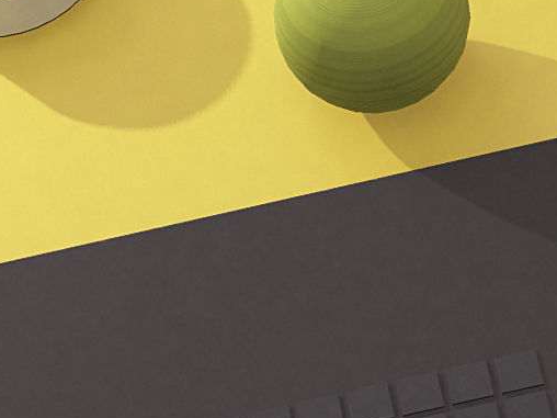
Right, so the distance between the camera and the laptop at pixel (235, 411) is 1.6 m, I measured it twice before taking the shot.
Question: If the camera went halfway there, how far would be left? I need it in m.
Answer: Going by the figure you gave, it's 0.8 m.

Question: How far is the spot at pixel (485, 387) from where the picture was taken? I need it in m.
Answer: 1.59 m.

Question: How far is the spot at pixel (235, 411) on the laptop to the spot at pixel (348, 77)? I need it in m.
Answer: It comes to 0.14 m.

